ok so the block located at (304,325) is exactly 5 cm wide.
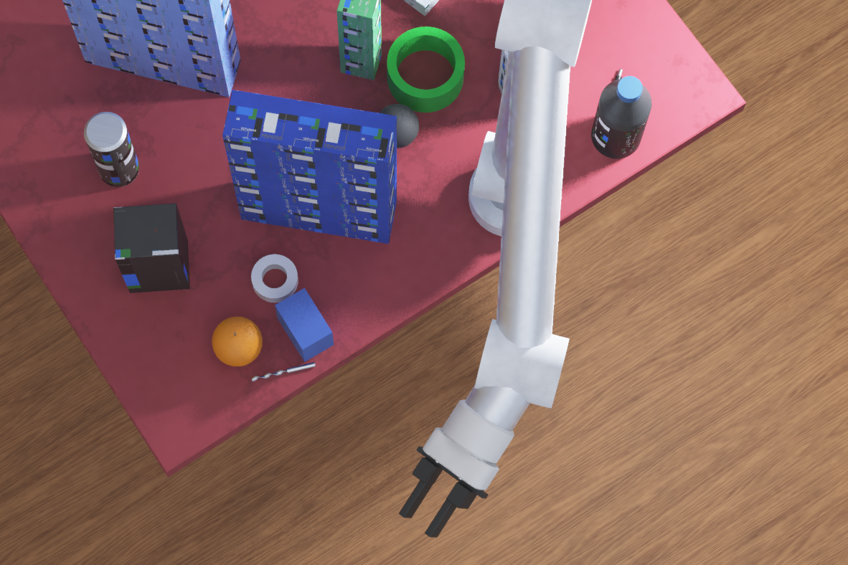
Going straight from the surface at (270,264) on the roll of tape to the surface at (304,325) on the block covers 11 cm.
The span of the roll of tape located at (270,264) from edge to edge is 6 cm.
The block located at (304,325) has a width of 5 cm.
